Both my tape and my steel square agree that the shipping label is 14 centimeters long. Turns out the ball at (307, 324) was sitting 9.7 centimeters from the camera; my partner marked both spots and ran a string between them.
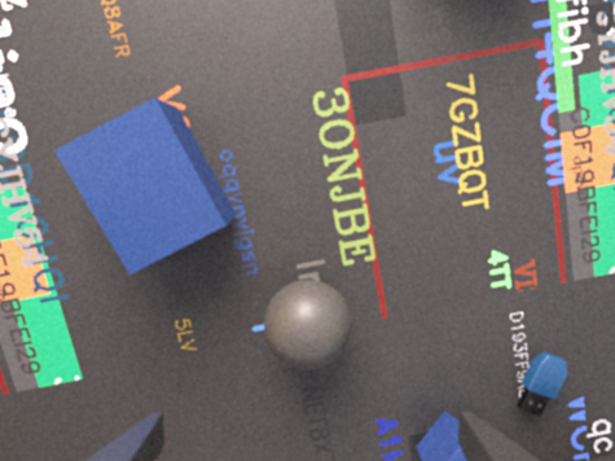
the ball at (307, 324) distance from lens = 9.7 centimeters.
